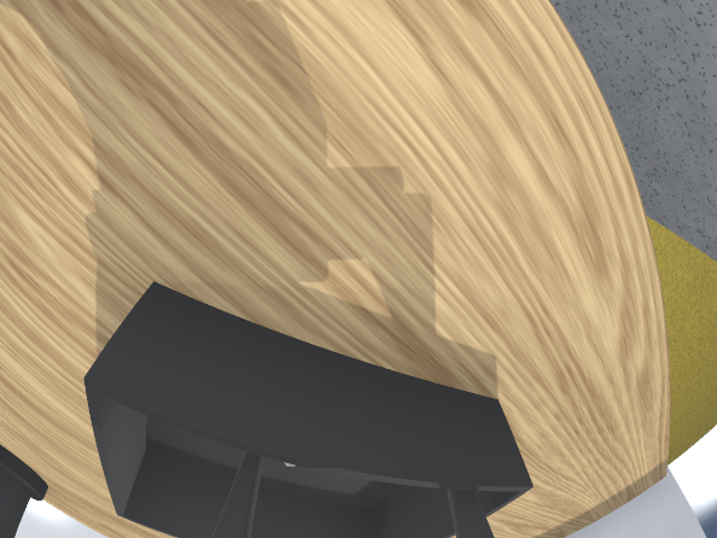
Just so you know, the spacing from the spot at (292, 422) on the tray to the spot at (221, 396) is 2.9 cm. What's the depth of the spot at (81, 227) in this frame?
around 13.2 cm
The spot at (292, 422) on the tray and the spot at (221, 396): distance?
2.9 cm
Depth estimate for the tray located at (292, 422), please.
around 12.5 cm
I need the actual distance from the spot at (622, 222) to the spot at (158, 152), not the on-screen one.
around 21.8 cm
